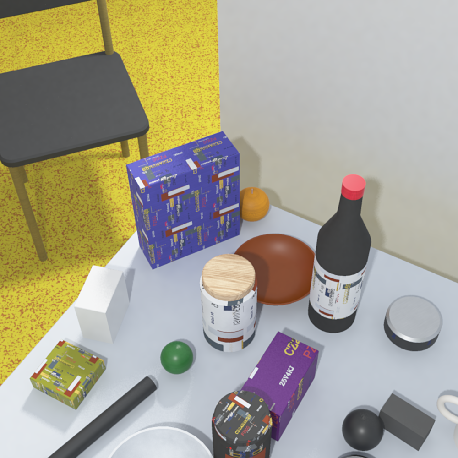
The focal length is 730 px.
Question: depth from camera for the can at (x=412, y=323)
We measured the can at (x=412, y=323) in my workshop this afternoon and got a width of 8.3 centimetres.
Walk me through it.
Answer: Actual span = 8.3 cm (your figure)
Edges: (386, 314), (439, 332)
Apparent span = √((439 − 386)² + (332 − 314)²) = 56 px
Depth = focal length × actual span / apparent span = 730 × 8.3 / 56 = 108.2 cm
